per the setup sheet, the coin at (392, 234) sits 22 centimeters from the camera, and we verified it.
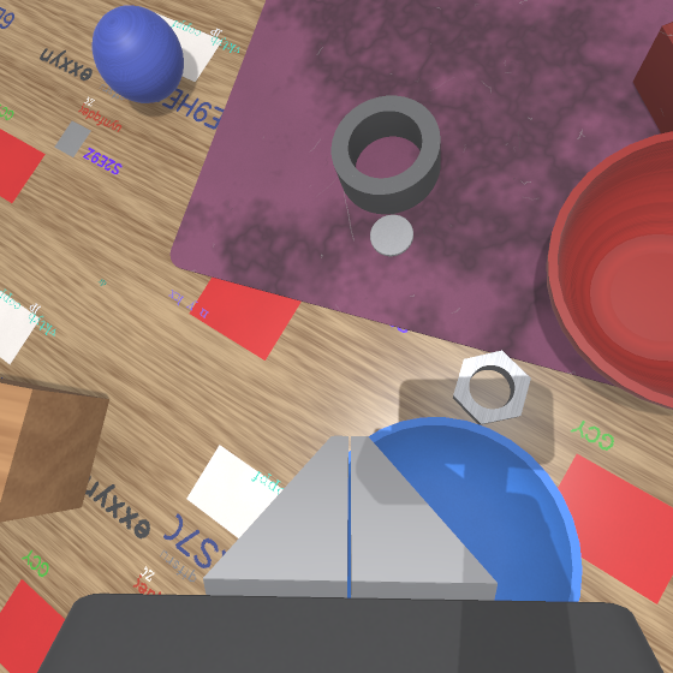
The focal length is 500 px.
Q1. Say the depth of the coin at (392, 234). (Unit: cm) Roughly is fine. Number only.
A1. 22

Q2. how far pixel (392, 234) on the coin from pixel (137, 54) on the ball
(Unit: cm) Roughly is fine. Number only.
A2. 14

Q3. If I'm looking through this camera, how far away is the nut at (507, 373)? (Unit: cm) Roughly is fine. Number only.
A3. 19

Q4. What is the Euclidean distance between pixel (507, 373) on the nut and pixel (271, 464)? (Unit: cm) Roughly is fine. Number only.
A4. 10

